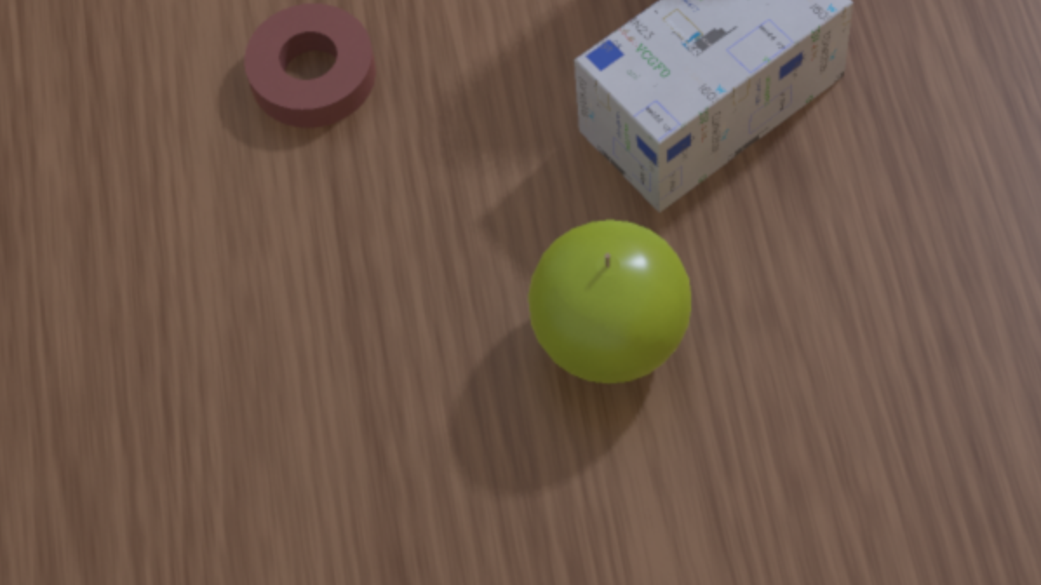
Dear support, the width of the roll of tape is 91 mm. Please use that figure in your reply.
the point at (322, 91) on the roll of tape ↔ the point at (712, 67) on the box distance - 288 mm.
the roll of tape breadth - 91 mm.
